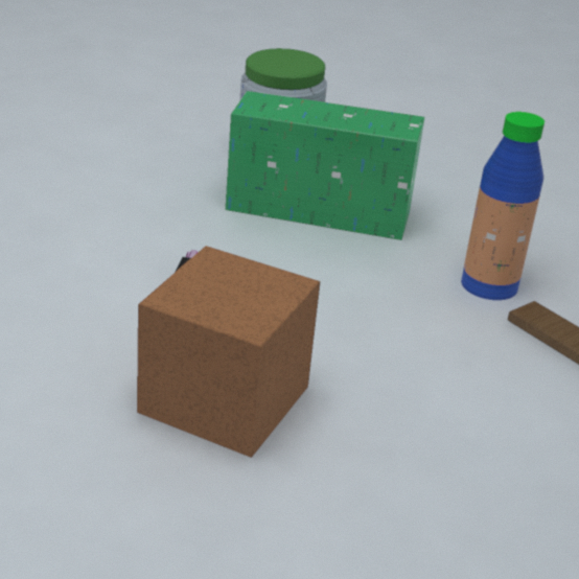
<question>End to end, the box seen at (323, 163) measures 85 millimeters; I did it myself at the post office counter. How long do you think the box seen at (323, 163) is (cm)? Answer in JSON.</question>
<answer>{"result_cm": 8.5}</answer>
